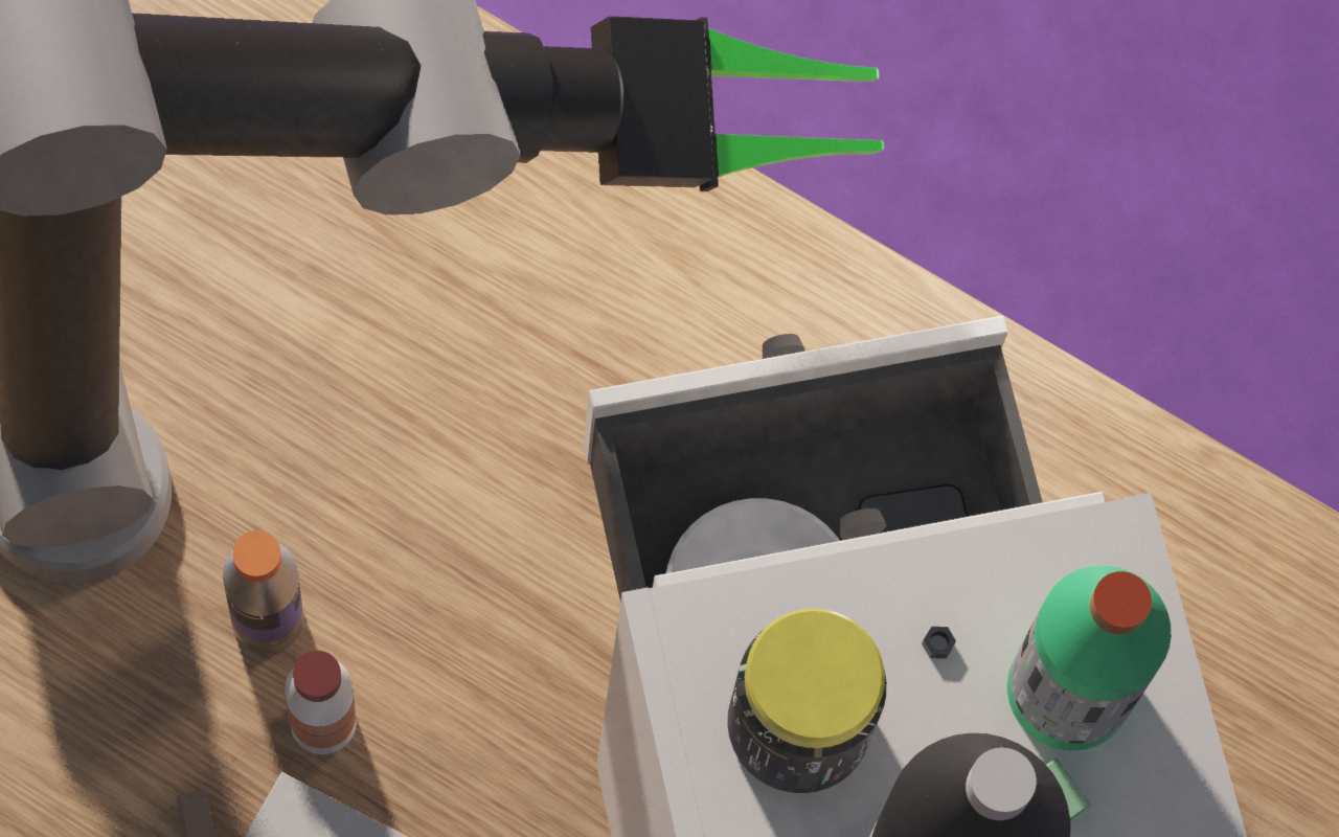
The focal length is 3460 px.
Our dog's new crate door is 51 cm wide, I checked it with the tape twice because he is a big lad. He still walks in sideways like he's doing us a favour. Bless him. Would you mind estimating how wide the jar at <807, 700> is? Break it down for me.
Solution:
Distance from the camera: about 181.3 cm
Edge pixels: (737, 673), (875, 728)
Size in the image = sqrt((875 - 737)^2 + (728 - 673)^2) = 149 px
True size = distance from the camera * size in the image / focal length = 181.3 * 149 / 3460 = 7.8 cm
